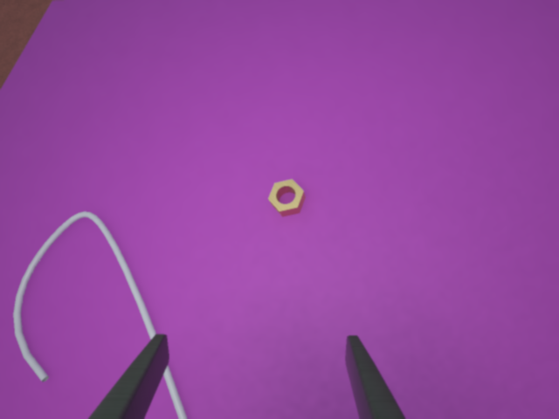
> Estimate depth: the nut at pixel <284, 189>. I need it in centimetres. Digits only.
35
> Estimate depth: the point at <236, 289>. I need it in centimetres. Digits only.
33
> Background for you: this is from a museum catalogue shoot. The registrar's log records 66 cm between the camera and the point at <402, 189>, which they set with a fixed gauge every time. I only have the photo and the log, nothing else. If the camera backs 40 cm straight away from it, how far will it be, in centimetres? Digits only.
106
